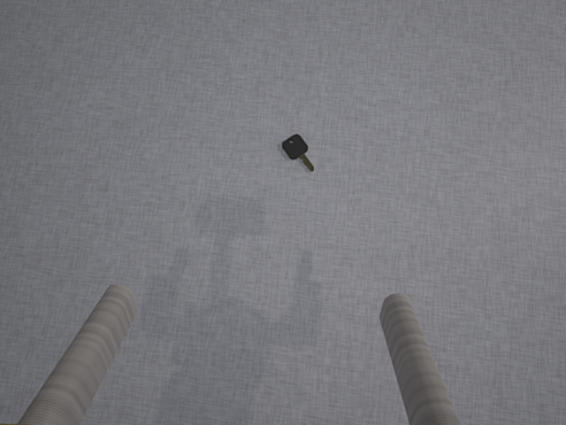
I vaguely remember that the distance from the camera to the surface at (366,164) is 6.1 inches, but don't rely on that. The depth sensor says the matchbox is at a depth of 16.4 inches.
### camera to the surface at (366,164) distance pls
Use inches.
12.7 inches

